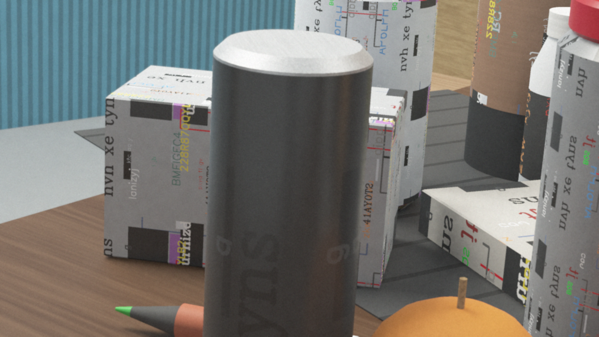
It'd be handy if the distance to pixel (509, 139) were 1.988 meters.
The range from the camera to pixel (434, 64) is 4.728 meters.
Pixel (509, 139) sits 0.726 meters from the camera.
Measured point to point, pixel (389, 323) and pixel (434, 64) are 4.37 meters apart.
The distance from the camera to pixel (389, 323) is 0.407 meters.
